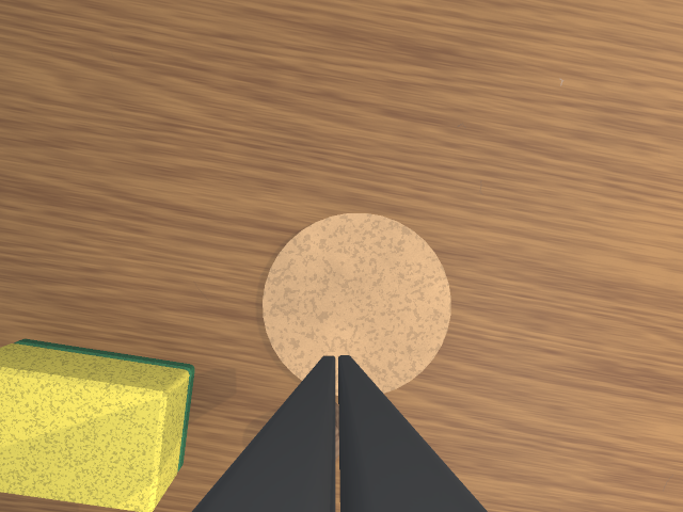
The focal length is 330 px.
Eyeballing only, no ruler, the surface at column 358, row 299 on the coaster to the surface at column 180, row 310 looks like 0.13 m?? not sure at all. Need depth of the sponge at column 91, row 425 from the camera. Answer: About 0.153 m.
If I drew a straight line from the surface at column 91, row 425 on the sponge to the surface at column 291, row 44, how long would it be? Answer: About 0.21 m, straight-line.
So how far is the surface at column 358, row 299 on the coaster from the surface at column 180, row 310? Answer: About 0.098 m.
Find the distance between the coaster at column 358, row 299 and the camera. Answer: It's about 0.177 m away.
